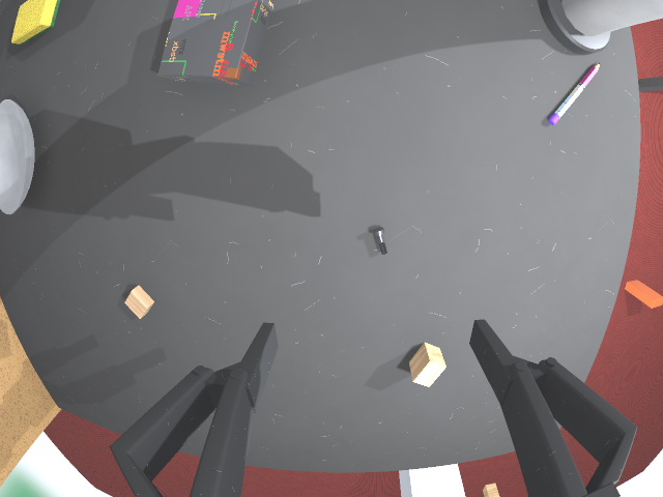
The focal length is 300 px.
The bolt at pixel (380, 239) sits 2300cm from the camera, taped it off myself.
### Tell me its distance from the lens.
Roughly 27cm. The 2300cm figure must have the wrong number or unit.

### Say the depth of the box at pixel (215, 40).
around 19.4cm

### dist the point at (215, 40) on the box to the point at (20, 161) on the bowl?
around 39.9cm

